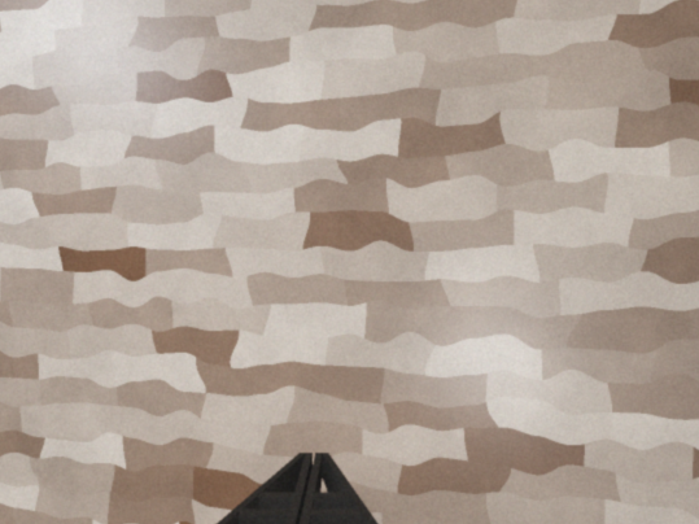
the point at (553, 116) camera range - 0.289 m
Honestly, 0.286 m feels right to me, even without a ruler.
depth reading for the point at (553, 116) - 0.289 m
